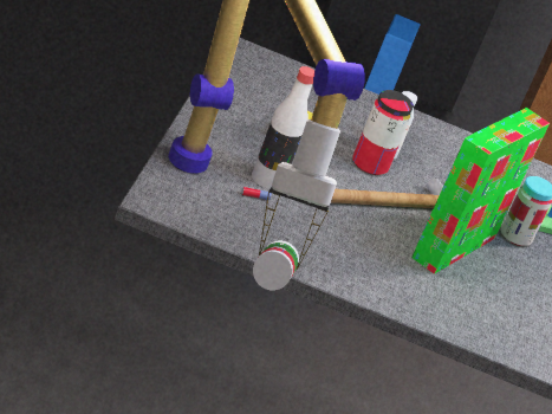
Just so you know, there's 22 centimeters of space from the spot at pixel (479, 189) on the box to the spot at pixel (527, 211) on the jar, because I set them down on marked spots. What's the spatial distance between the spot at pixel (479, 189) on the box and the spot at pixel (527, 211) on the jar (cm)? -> Using the given value, 22 centimeters.
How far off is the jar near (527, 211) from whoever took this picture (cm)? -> That's 313 centimeters.
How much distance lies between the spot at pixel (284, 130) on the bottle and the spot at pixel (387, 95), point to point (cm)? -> I get 26 centimeters.
